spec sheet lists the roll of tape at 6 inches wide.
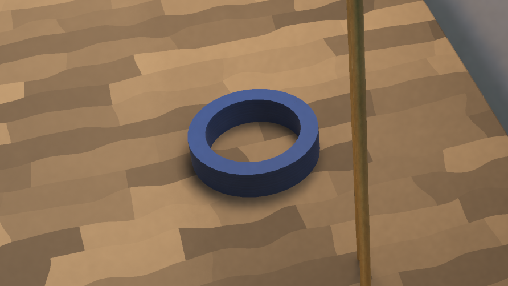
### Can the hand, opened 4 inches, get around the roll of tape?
No

